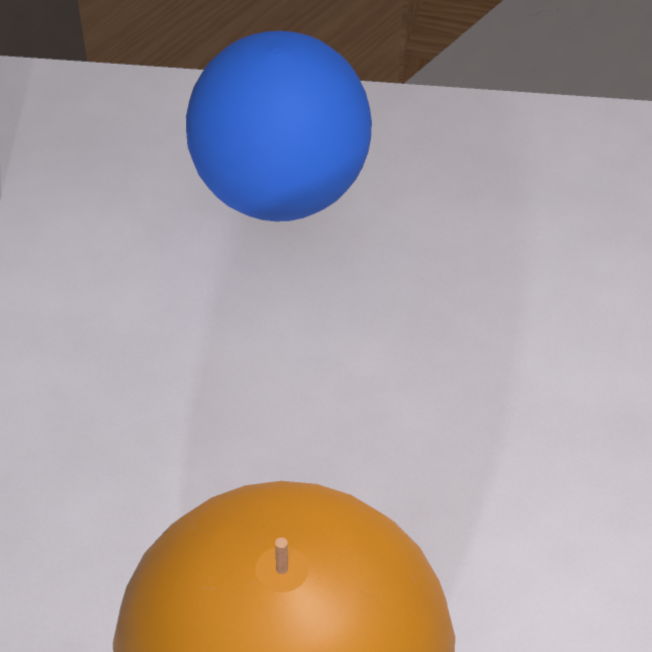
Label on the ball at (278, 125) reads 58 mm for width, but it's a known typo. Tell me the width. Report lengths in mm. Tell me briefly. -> For the ball at (278, 125), the width is 56 mm.
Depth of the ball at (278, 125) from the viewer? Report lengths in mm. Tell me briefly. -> The ball at (278, 125) is at a depth of 405 mm.
